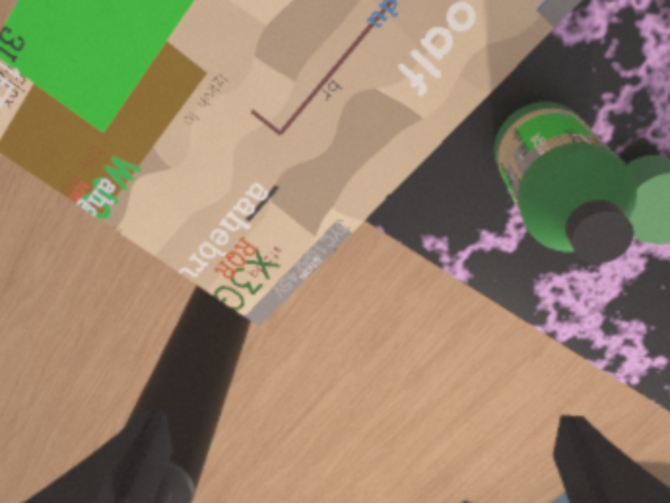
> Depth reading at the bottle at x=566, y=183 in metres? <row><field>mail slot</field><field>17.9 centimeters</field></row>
The depth is 0.299 m.
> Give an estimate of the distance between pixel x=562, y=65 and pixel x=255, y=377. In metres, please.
About 1.098 m, straight-line.
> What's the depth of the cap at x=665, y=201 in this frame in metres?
Estimated at 0.376 m.
